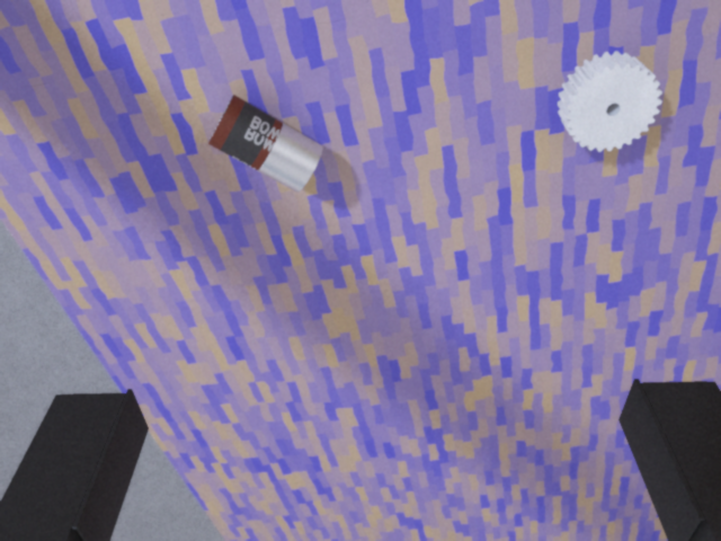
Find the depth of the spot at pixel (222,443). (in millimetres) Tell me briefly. Estimated at 575 mm.
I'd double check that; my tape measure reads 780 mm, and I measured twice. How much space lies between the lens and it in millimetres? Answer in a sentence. The answer is 780 mm.
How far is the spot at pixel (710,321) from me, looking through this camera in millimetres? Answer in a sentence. That's 629 mm.
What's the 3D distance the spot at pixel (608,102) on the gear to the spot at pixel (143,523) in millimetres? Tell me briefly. 3581 mm
